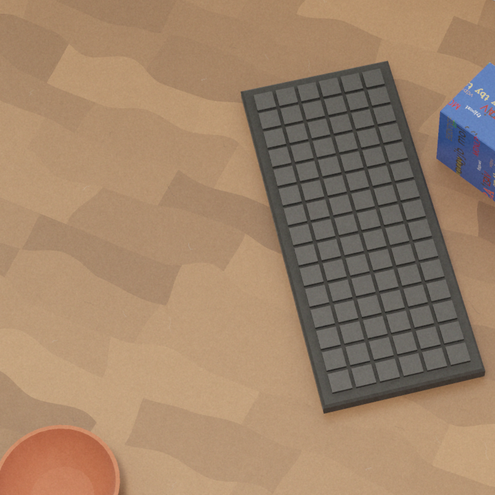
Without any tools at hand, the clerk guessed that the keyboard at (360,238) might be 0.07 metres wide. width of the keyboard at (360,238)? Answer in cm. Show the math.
Depth ≈ 138.2 cm
Opposite edges: (282, 254), (436, 214)
Size in pixels = sqrt((436 - 282)^2 + (254 - 214)^2) = 159 px
Focal length ≈ 1700 px
True size = depth * size in pixels / focal length = 138.2 * 159 / 1700 = 12.9 cm
